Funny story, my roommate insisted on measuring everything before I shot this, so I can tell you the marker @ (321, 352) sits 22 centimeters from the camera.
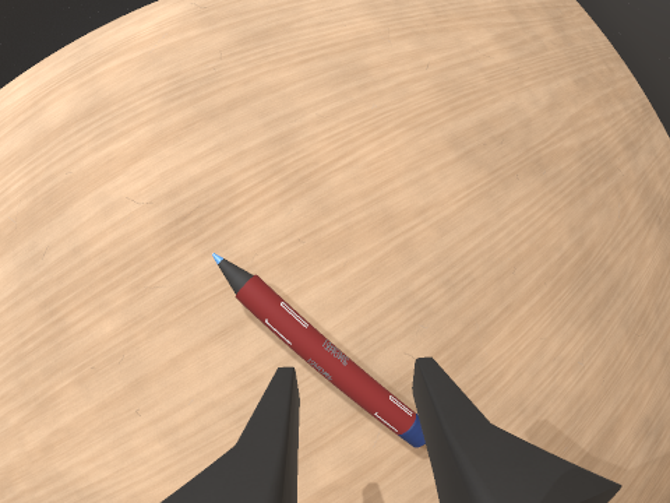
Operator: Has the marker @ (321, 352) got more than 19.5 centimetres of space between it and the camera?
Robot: Yes.
